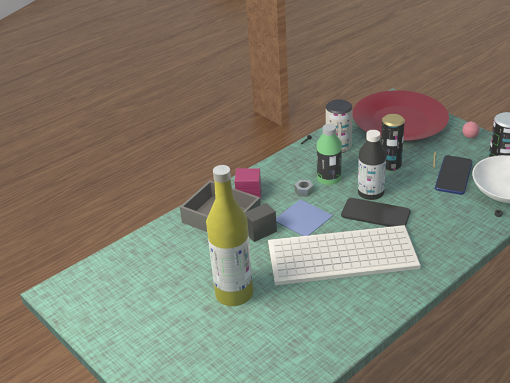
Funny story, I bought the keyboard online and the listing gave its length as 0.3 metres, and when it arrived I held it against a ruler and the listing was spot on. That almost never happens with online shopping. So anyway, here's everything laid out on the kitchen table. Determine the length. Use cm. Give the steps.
Real size ~ 30.0 cm (your figure)
Answer: 30.0 cm
